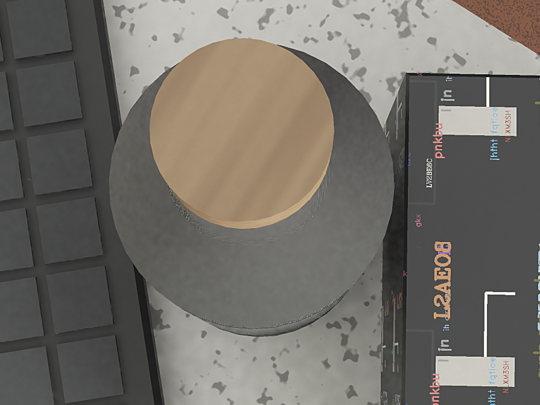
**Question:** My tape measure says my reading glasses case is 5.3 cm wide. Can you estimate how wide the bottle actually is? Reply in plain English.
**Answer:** Just about 5.9 cm.

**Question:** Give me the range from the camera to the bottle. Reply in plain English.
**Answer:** I'd say 31.4 cm.

